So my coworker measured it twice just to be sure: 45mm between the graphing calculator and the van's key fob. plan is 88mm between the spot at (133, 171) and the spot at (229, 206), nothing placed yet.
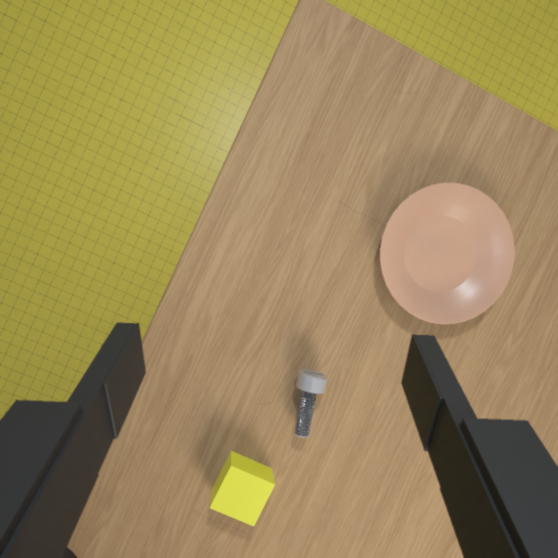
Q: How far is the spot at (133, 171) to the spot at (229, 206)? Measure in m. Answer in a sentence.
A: The direct distance between the spot at (133, 171) and the spot at (229, 206) works out to 0.992 m.
